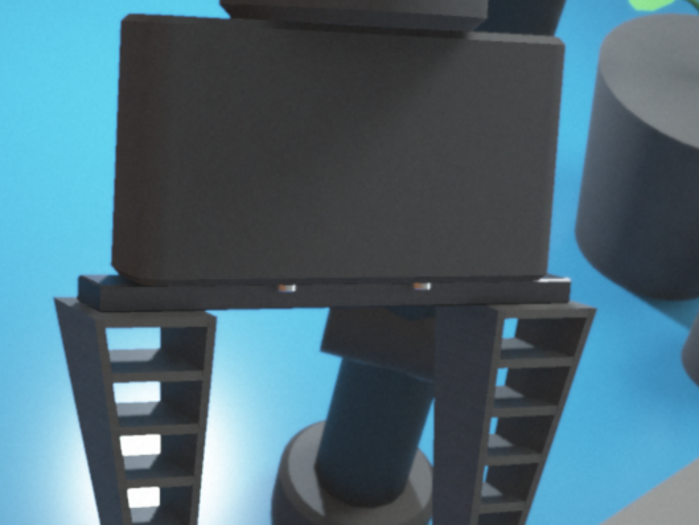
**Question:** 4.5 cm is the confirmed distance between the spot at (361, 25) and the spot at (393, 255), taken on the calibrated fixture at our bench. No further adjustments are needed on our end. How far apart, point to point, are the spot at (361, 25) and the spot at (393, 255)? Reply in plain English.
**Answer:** You said it's 4.5 cm.

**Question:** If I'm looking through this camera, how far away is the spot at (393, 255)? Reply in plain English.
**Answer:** The camera is 33.5 cm from the spot at (393, 255).

